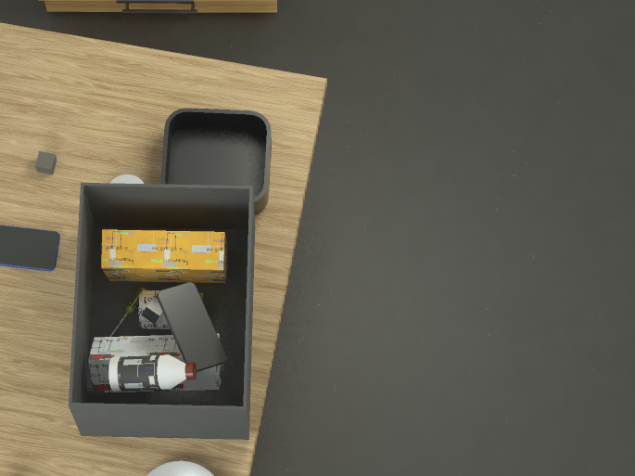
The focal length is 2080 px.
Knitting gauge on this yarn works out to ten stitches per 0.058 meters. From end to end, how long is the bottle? About 0.15 meters, I think.
